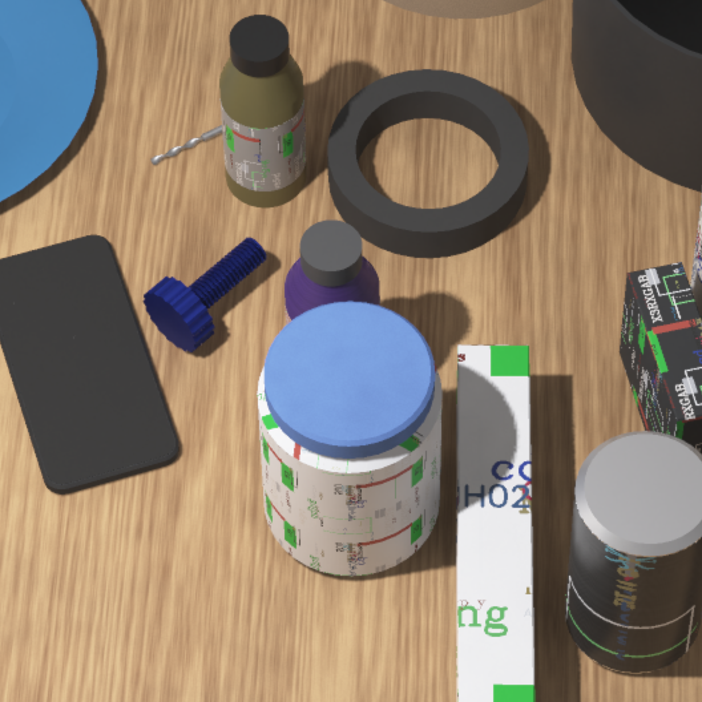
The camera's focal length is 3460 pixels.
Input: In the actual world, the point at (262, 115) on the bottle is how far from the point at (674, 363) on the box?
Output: 0.25m
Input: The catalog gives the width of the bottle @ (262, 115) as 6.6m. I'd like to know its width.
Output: That 6.6m doesn't fit this picture. I'd estimate 0.04m.
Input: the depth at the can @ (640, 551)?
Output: 1.56m
